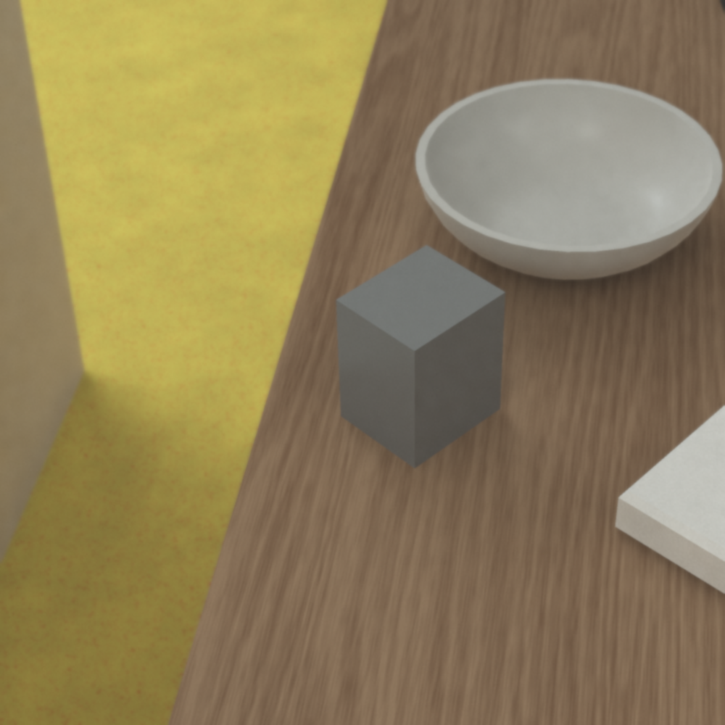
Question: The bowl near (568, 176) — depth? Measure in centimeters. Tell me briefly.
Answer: 56.6 cm or so.

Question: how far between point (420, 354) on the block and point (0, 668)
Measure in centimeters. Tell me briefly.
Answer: Roughly 85.4 cm in a straight line.

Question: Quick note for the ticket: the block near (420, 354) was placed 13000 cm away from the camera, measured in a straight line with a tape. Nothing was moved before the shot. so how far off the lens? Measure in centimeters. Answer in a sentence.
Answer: I think there's been a mix-up: it looks like 44.2 cm, not 13000 cm.

